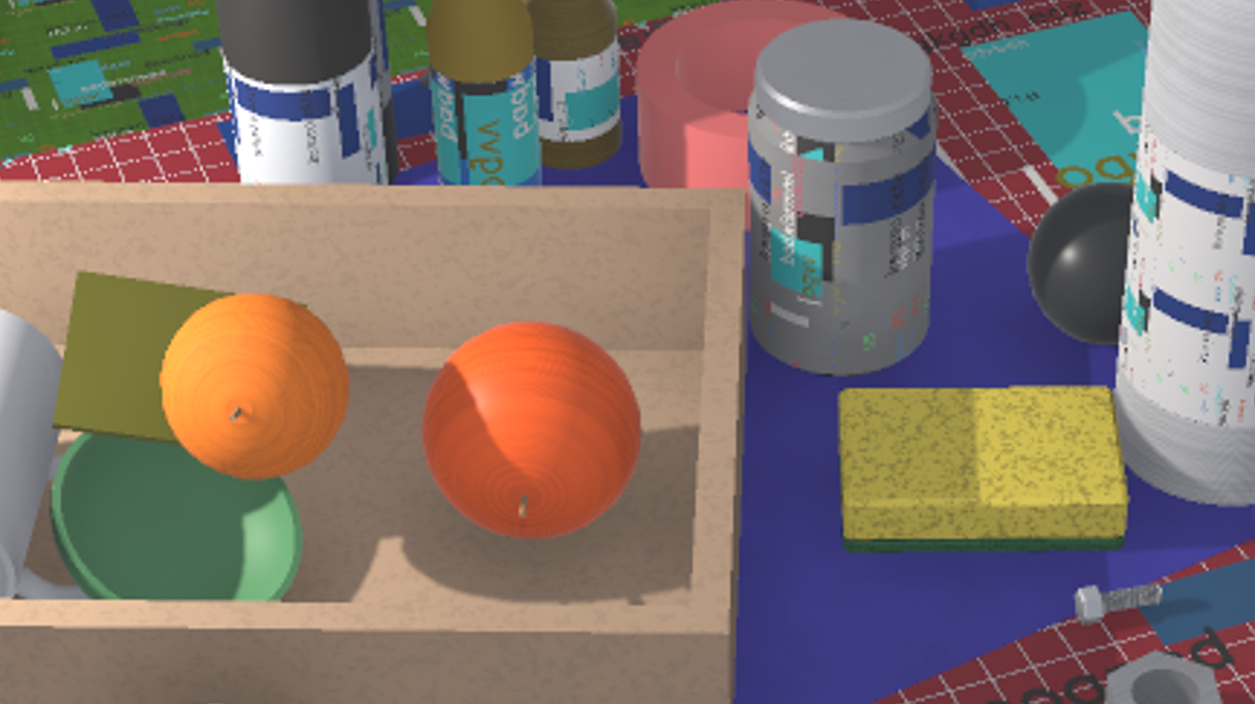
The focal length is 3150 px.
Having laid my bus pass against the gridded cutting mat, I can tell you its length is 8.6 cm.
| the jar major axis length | 14.1 cm. |
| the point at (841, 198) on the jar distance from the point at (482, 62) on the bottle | 17.5 cm. |
